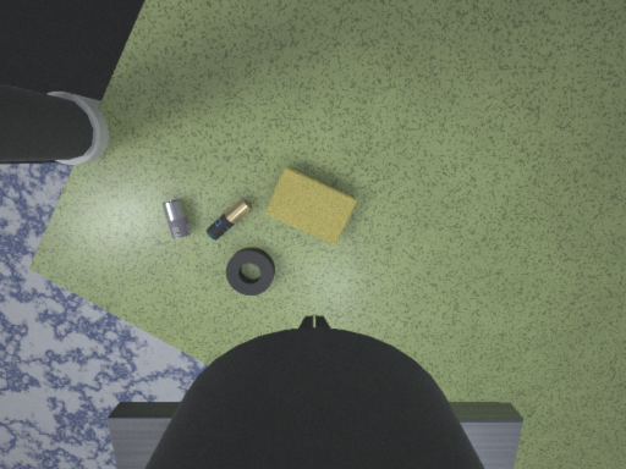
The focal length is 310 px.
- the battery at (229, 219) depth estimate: 0.42 meters
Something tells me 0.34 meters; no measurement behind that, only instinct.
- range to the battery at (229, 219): 0.42 meters
